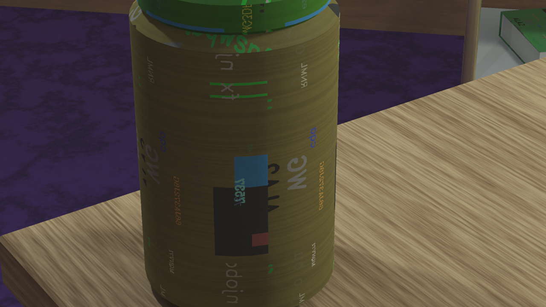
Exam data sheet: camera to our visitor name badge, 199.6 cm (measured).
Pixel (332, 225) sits 54.3 cm from the camera.
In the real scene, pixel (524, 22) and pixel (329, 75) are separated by 117.9 cm, point to point.
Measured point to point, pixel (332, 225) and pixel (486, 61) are 110.8 cm apart.
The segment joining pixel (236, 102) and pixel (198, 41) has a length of 2.8 cm.
